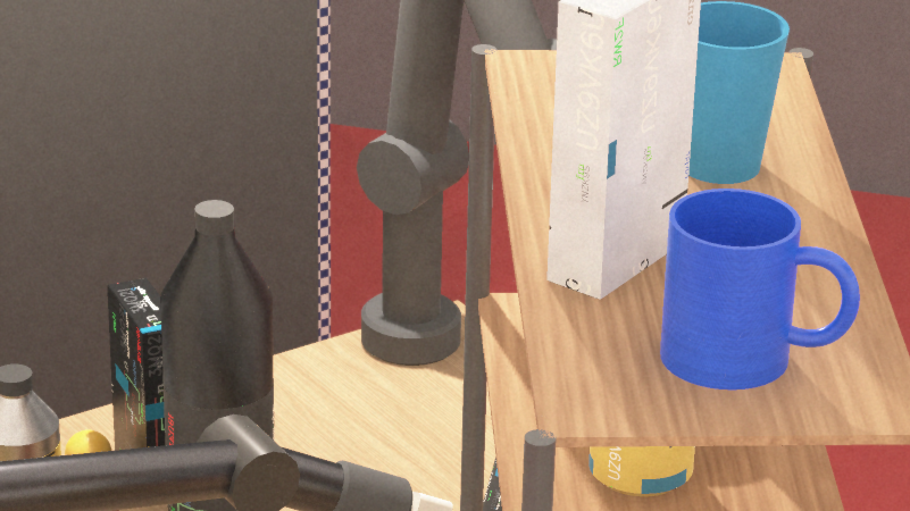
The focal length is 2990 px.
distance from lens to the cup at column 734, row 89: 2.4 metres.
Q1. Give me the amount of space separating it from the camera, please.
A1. 2.4 metres.

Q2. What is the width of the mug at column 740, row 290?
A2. 0.14 metres.

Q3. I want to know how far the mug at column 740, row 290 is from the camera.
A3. 2.13 metres.

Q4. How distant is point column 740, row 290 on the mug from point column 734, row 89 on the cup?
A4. 0.32 metres.

